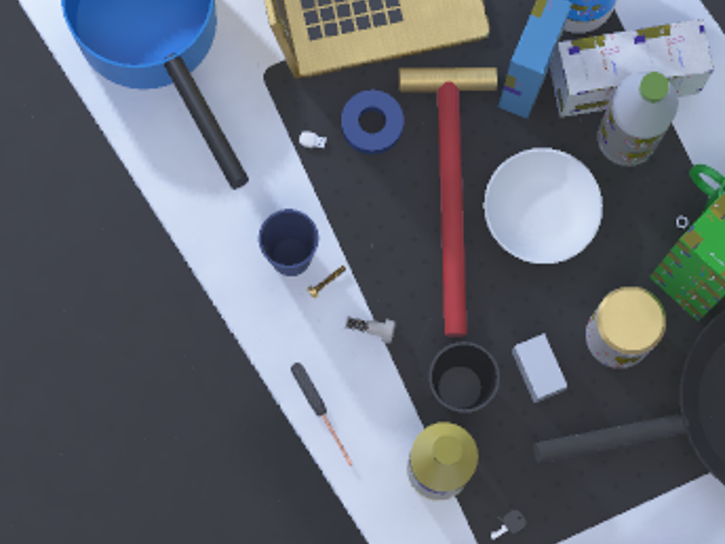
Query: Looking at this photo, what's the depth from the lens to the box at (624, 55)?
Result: 2.22 m
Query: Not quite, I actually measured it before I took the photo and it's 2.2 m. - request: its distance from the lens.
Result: 2.2 m
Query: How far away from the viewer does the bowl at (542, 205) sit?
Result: 2.26 m
